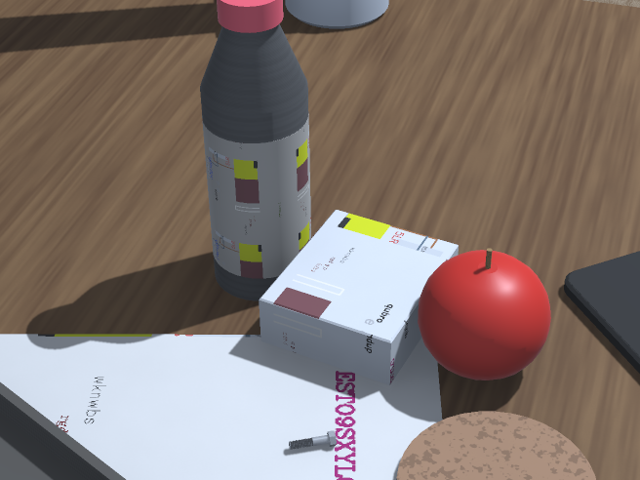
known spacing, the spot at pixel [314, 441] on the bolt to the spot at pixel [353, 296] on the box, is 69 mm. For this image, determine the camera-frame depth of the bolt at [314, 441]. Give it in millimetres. 489 mm
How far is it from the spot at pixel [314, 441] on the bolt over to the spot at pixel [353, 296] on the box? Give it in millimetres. 69 mm
